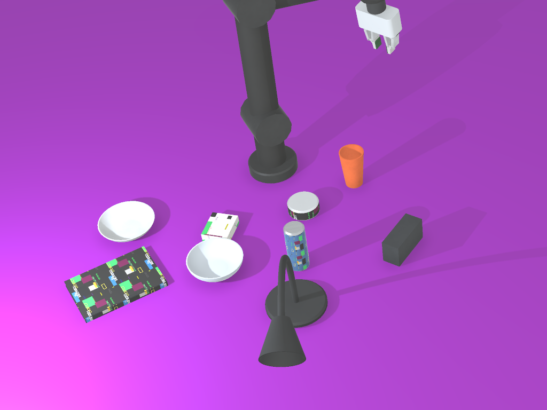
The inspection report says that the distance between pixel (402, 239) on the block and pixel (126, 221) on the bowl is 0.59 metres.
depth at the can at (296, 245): 2.14 metres
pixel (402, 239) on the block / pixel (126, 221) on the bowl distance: 0.59 metres
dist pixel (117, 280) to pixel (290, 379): 0.43 metres
